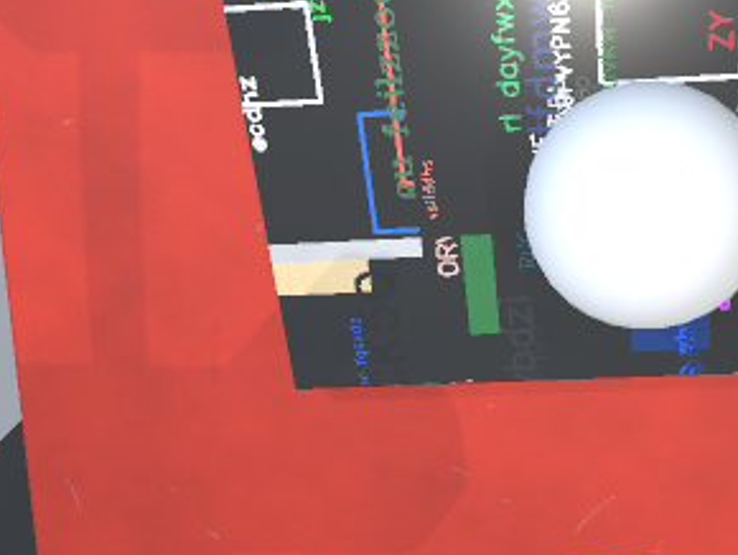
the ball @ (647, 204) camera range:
220 mm
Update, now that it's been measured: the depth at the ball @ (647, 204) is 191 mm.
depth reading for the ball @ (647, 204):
191 mm
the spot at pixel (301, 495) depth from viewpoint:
306 mm
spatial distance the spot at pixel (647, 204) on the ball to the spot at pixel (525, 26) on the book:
61 mm
